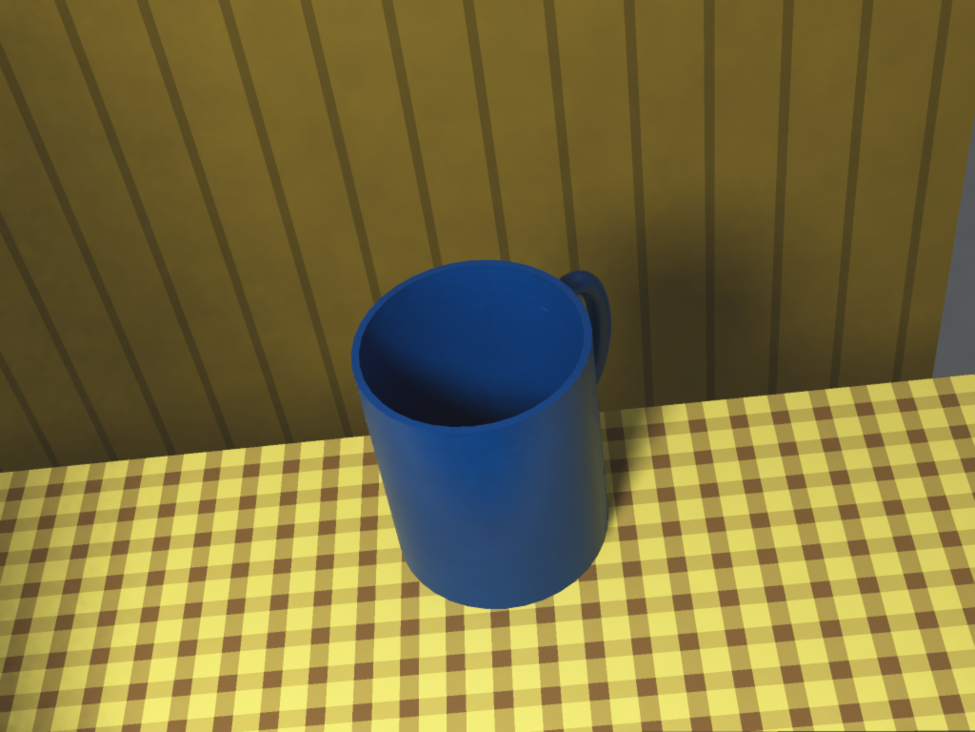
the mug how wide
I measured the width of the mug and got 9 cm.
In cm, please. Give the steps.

Actual size = 9.0 cm (your figure)
Answer: 9.0 cm
